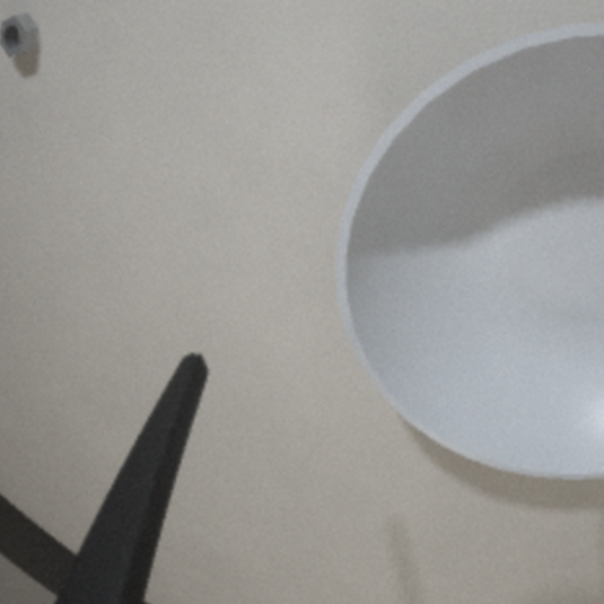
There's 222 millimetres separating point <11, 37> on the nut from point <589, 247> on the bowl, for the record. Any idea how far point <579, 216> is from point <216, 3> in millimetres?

129

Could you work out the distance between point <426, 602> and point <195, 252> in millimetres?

261

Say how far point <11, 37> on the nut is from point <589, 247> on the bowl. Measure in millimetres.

222

